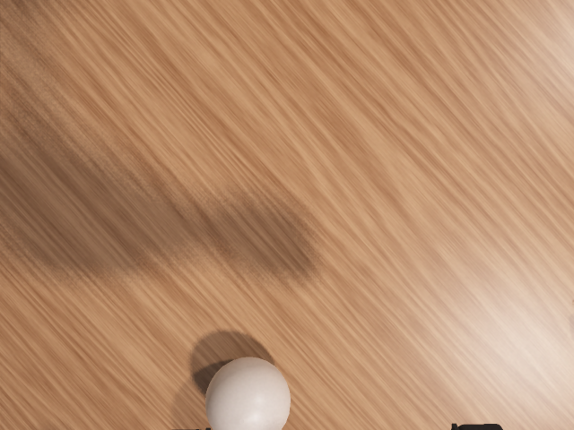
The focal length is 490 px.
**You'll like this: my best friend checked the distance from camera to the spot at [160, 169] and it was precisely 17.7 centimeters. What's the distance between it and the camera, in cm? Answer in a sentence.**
The depth is 17.7 centimeters.

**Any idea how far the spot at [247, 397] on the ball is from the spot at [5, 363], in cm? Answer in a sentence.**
It comes to 9.9 centimeters.

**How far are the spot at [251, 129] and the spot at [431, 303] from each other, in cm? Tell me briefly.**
Straight line: 8.9 centimeters.

